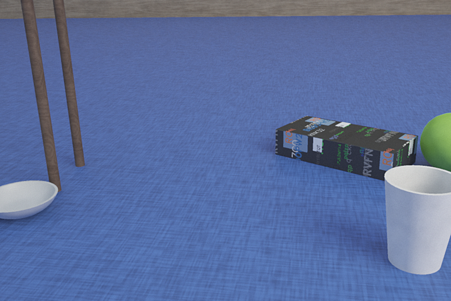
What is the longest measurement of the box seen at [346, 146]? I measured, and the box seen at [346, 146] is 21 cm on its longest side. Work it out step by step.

Real size ~ 21.0 cm (from the question)
Answer: 21.0 cm
